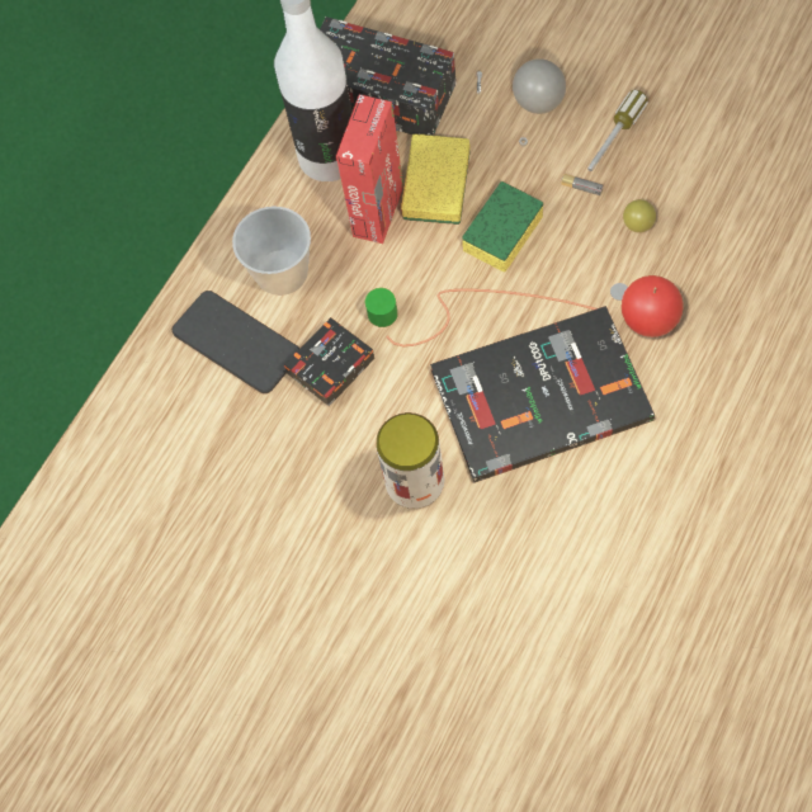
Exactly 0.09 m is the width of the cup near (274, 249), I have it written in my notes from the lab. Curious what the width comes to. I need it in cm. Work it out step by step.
True size: about 9.0 cm, as given
No estimate is needed, so the answer is 9.0 cm.
